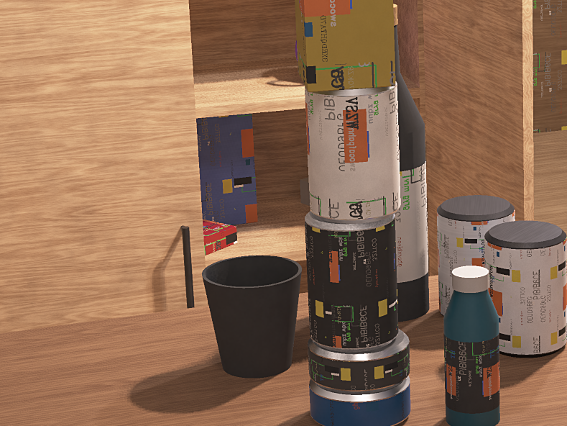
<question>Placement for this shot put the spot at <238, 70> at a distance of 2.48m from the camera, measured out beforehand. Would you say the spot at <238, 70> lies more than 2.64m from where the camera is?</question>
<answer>No</answer>
